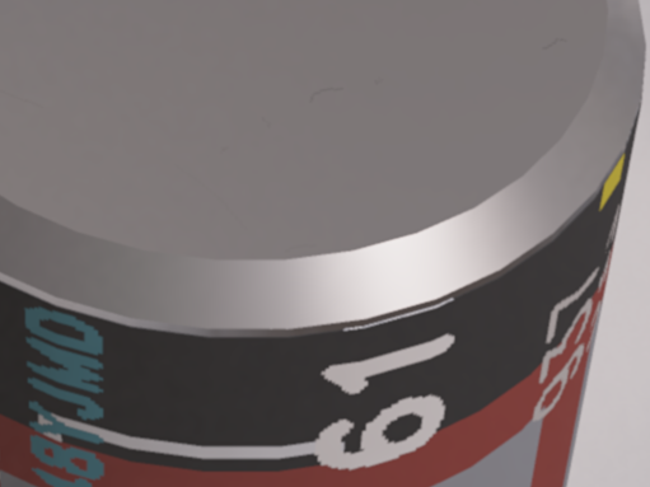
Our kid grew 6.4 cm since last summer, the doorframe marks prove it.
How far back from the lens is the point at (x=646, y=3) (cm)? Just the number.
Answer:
41.3
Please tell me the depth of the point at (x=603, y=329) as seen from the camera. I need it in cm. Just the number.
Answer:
37.1
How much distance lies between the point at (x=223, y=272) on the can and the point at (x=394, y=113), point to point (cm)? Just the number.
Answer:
2.3
